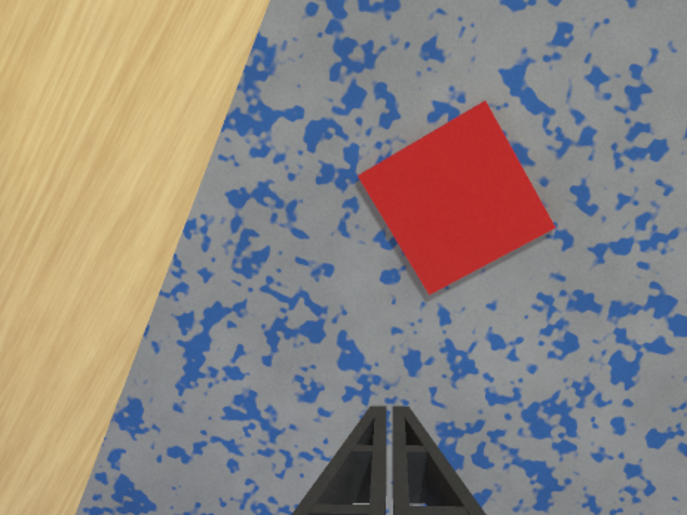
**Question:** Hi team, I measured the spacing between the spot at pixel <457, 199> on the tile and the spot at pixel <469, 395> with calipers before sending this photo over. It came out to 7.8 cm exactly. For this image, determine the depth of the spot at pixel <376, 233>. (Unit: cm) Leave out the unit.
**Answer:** 27.3

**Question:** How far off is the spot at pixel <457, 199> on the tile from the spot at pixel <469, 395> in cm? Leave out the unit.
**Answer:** 7.8

